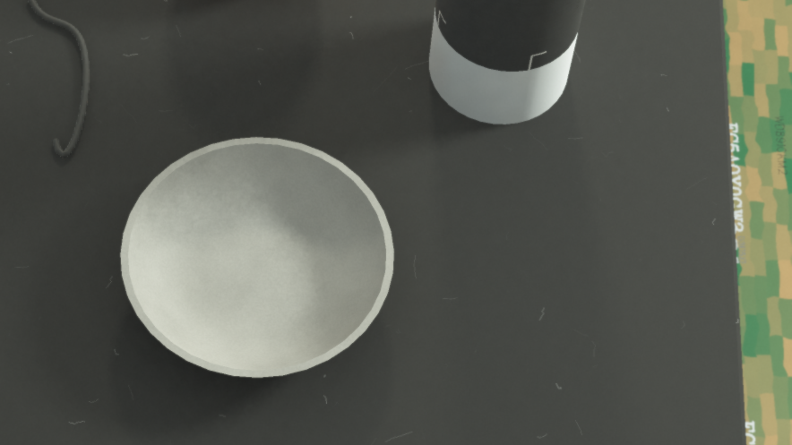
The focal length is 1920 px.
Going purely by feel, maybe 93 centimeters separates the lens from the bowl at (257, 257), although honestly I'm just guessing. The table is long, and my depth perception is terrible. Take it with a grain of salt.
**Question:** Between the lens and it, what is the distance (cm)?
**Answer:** 78 centimeters from the camera.

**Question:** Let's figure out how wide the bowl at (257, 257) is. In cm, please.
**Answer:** 10.8 centimeters or so.

